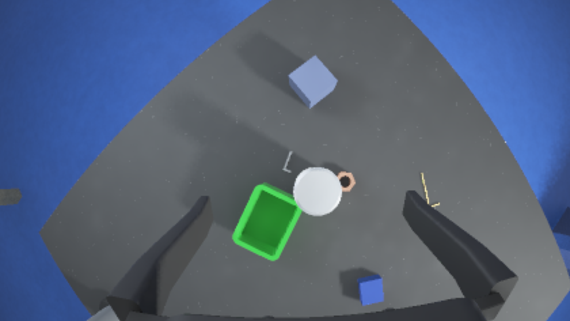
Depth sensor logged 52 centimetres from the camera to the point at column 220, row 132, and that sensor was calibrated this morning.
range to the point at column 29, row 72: 154 centimetres
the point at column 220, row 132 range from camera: 52 centimetres
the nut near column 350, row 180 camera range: 49 centimetres
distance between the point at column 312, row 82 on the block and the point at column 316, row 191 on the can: 18 centimetres
